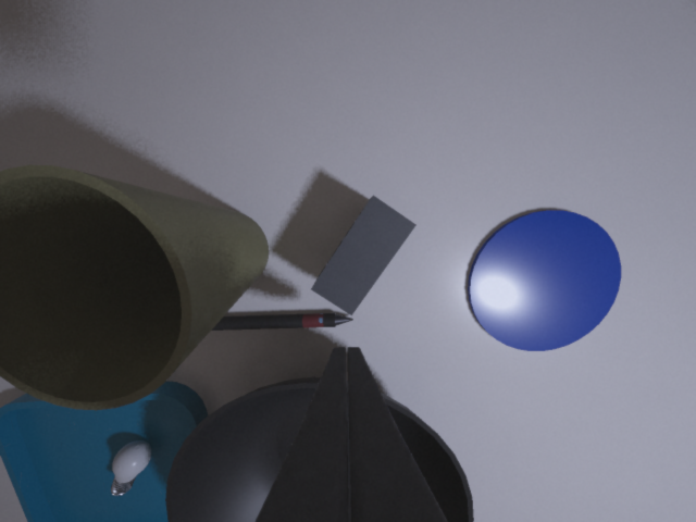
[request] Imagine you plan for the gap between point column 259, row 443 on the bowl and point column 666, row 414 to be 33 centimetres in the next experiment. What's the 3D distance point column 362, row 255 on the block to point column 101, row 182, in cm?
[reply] Approximately 10.1 cm.
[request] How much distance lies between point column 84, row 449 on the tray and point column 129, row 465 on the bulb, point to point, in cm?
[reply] Approximately 6.2 cm.
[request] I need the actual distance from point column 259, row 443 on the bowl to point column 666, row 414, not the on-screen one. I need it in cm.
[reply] Approximately 30.6 cm.
